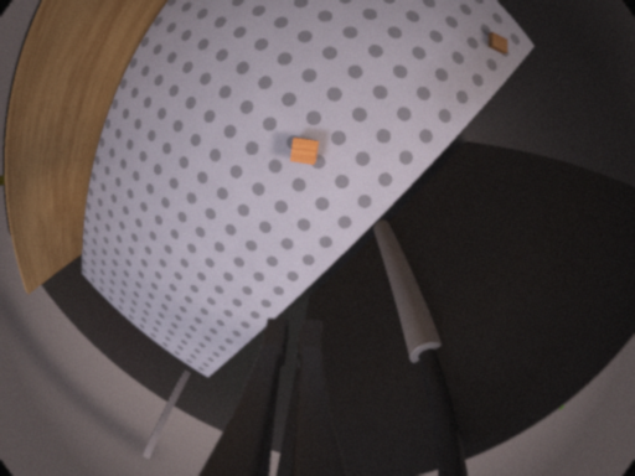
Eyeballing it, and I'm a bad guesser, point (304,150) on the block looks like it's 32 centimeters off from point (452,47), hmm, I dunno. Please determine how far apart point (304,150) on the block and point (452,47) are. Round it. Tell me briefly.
About 30 centimeters apart.

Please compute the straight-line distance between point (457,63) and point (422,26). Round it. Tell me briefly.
About 8 centimeters apart.

